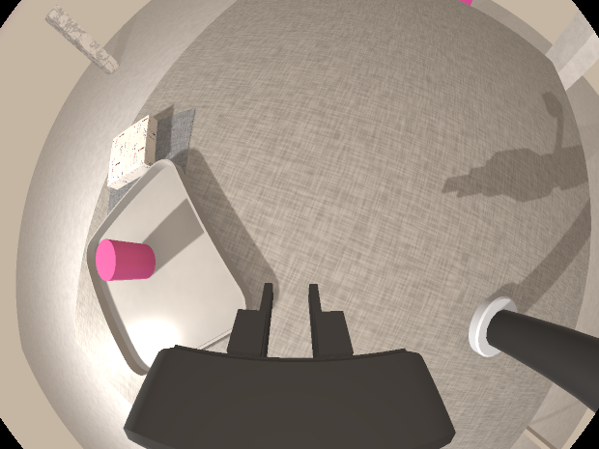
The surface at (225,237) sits 27.9 centimeters from the camera.
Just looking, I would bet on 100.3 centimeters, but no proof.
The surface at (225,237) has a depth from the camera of 27.9 centimeters.
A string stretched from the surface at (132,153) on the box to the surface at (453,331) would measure 57.2 centimeters.
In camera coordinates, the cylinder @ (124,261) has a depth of 22.1 centimeters.
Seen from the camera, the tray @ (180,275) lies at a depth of 27.6 centimeters.
